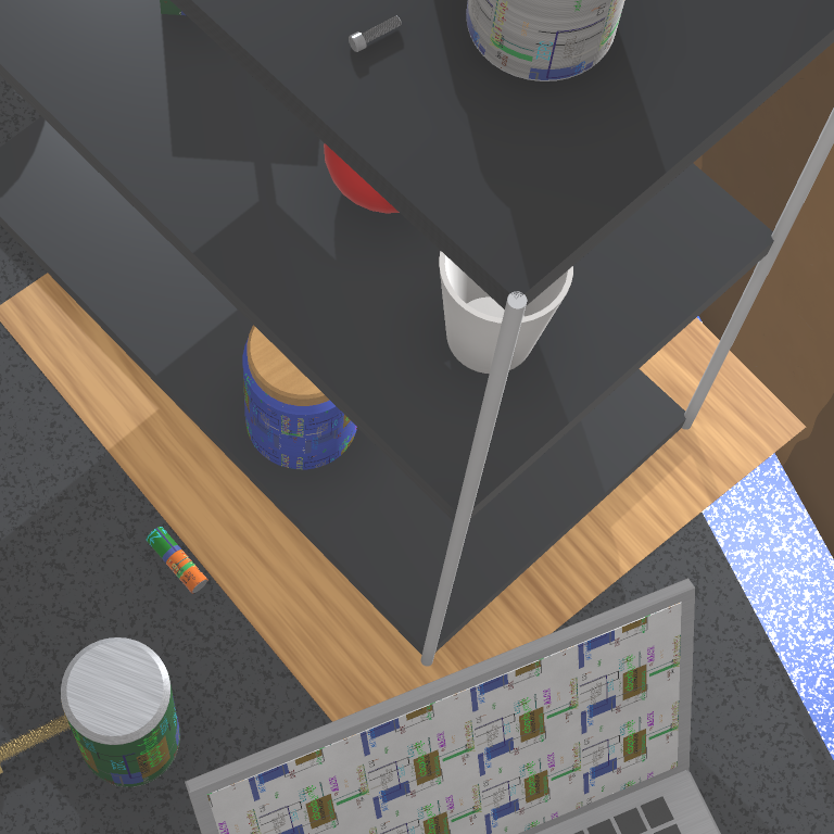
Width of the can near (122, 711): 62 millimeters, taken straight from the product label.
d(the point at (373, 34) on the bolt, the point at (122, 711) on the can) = 470 millimeters.
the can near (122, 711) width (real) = 62 millimeters.
